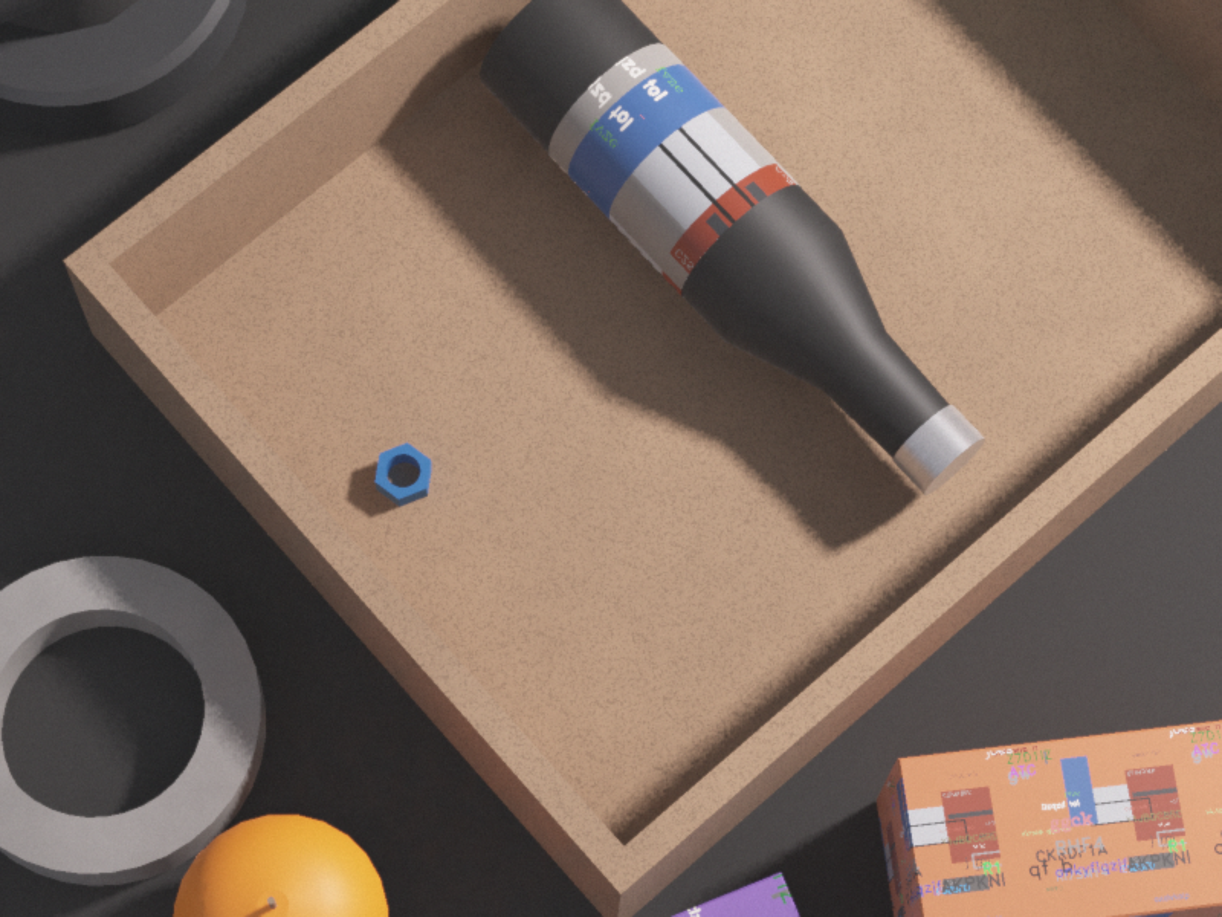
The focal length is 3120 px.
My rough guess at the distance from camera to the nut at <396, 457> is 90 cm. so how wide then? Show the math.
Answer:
Depth ≈ 115.1 cm
Opposite edges: (378, 471), (429, 479)
Apparent size = √((429 - 378)² + (479 - 471)²) = 52 px
Physical size = depth × apparent size / focal length = 115.1 × 52 / 3120 = 1.9 cm
